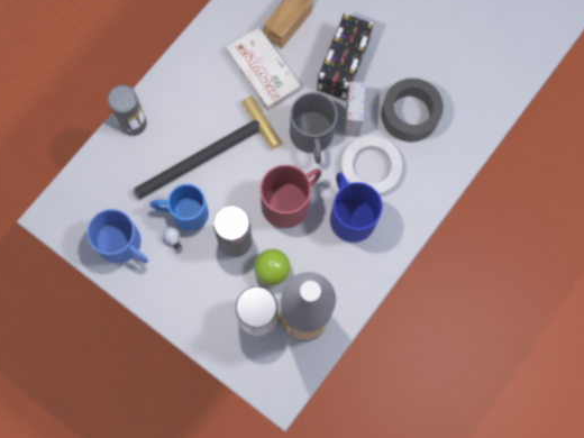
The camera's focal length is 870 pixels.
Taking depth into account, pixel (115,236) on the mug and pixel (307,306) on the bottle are 48 centimeters apart.
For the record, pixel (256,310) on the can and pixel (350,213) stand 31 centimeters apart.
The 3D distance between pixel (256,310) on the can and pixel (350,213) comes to 31 centimeters.
